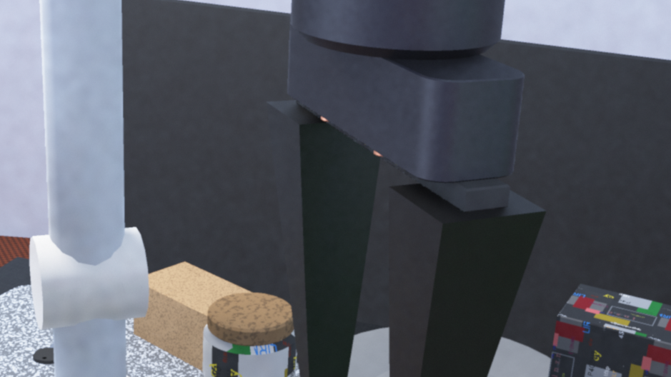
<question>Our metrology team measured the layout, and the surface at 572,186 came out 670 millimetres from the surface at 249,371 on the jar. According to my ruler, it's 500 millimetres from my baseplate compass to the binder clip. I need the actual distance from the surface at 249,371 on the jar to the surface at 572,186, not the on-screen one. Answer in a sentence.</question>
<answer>The distance from the surface at 249,371 on the jar to the surface at 572,186 is 670 millimetres.</answer>
